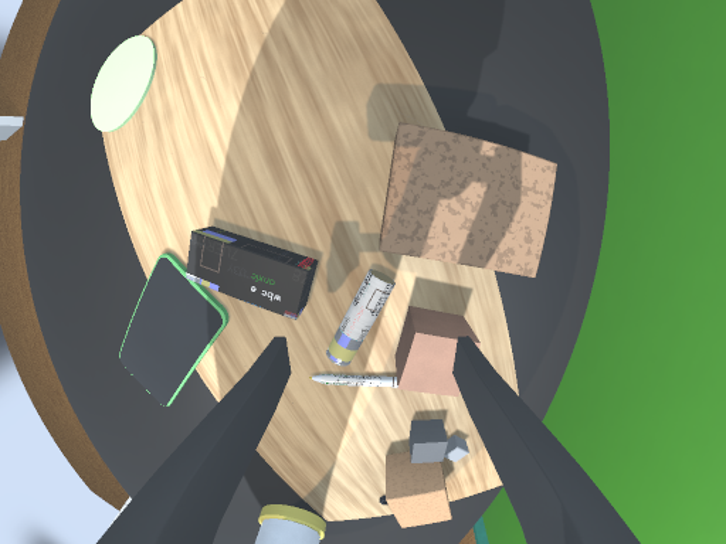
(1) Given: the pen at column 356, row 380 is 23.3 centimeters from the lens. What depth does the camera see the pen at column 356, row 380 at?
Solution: 23.3 centimeters
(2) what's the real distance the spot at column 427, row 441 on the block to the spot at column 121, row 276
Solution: 35.4 centimeters
